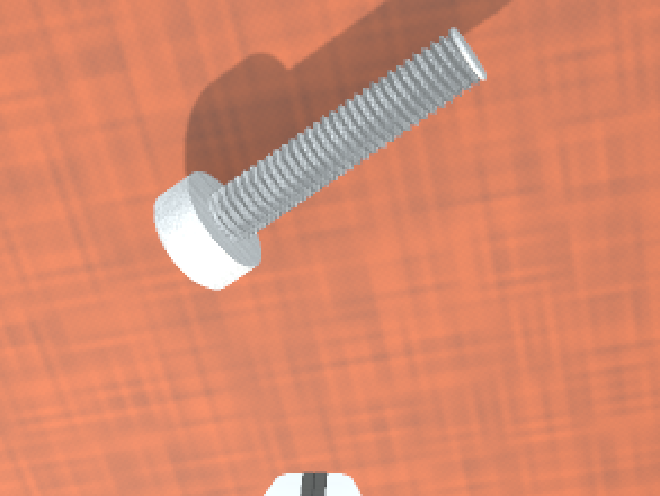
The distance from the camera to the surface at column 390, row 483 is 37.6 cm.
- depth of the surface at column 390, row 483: 37.6 cm
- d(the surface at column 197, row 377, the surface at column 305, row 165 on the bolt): 10.5 cm
